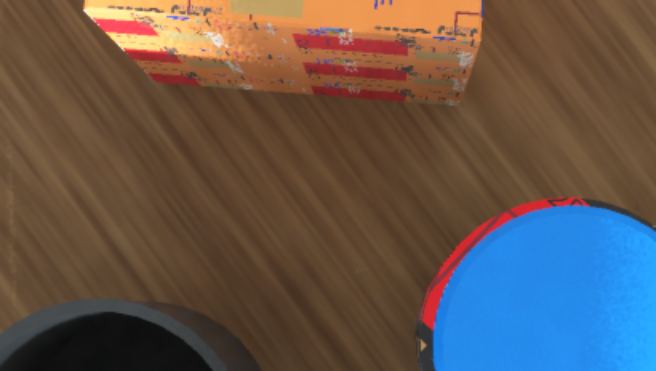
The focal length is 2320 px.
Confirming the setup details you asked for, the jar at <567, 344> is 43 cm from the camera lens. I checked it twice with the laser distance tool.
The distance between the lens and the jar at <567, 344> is 43 cm.
